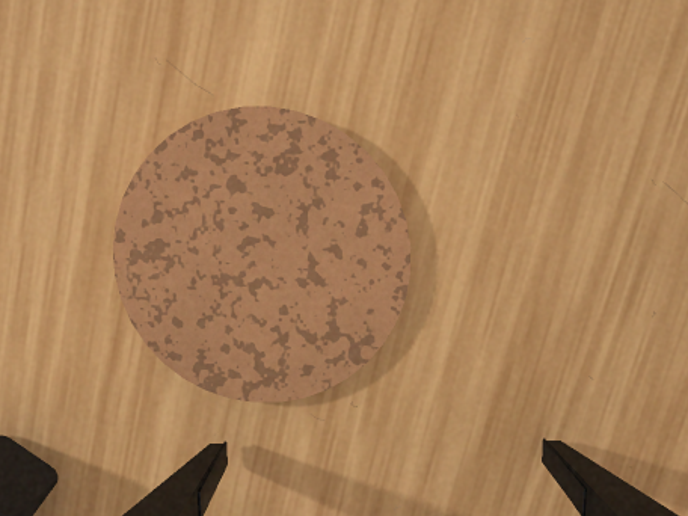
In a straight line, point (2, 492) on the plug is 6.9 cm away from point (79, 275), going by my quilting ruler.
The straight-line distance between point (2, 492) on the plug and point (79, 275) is 6.9 cm.
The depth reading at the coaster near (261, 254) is 13.9 cm.
